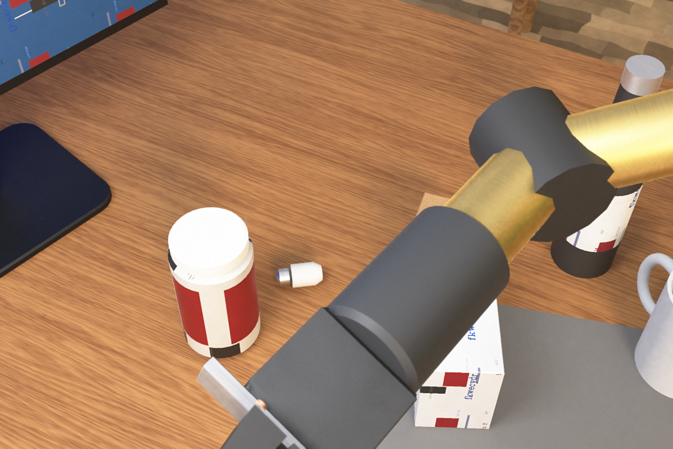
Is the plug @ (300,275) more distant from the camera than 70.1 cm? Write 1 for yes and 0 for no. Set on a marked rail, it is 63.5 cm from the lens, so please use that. 0
